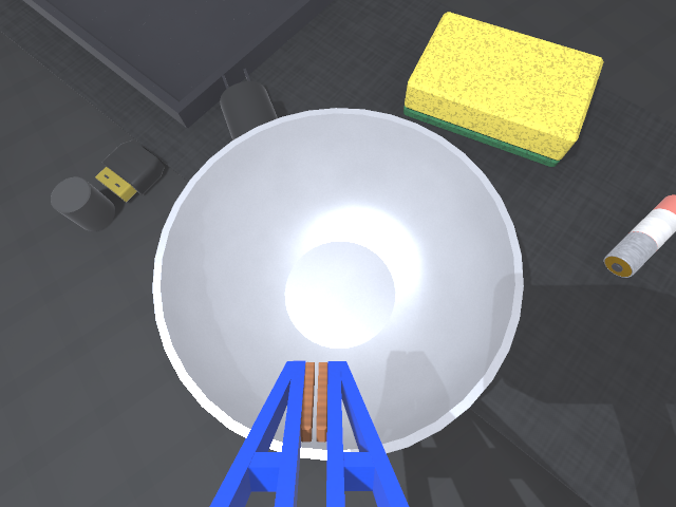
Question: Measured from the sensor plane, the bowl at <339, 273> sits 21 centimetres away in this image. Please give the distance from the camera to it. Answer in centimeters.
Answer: 21

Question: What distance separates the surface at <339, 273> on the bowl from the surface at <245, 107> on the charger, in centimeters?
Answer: 10

